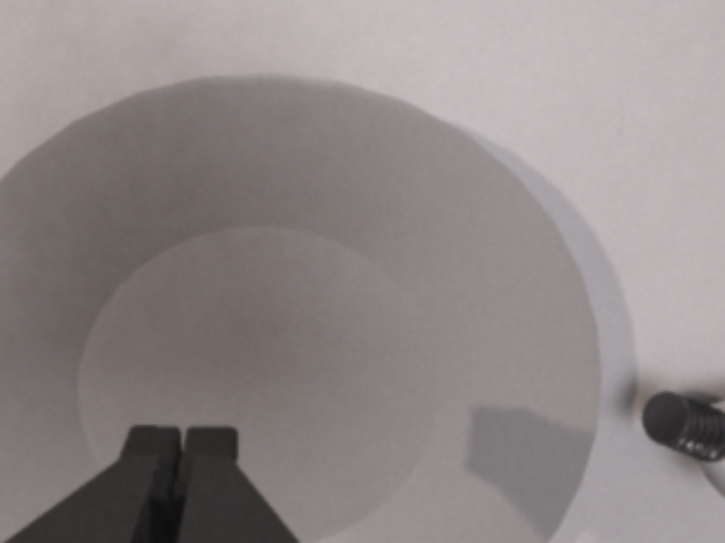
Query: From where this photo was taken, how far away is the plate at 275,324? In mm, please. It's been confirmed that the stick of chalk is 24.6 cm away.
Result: 177
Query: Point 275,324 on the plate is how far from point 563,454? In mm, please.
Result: 98
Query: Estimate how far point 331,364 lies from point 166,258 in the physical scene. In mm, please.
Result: 63
